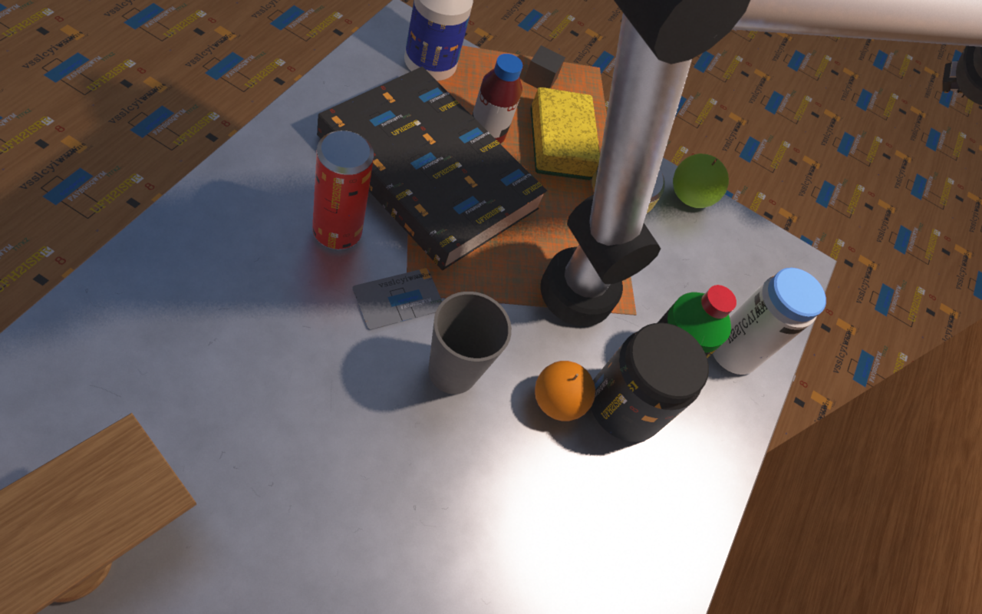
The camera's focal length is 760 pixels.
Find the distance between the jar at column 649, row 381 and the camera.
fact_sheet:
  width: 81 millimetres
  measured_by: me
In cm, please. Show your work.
True size = 8.1 cm, as given
Edge pixels: (616, 351), (679, 413)
Size in the image = sqrt((679 - 616)^2 + (413 - 351)^2) = 88 px
Depth = focal length * true size / size in the image = 760 * 8.1 / 88 = 70.0 cm
